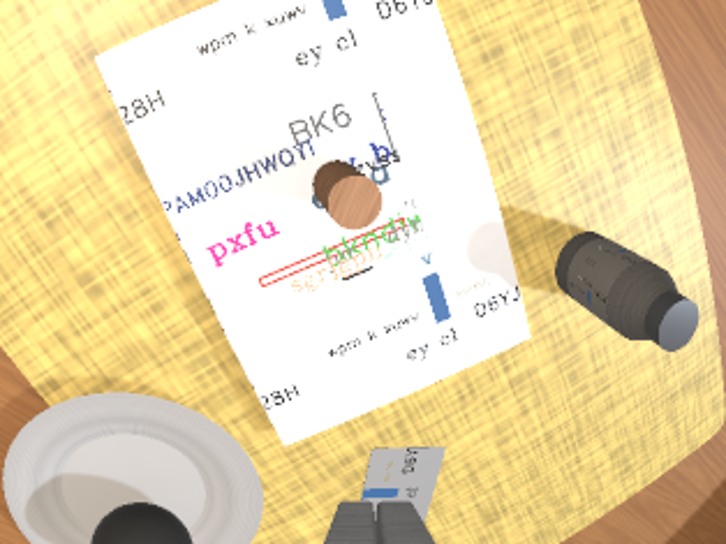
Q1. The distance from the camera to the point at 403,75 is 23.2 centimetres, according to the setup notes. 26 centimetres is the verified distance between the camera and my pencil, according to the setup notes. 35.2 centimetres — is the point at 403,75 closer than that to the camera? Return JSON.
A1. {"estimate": true}

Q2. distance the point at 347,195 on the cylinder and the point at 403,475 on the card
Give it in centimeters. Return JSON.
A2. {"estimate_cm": 17.9}

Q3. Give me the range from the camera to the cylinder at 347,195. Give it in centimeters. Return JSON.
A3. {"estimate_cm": 20.9}

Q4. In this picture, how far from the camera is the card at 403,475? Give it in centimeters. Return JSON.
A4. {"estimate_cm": 31.8}

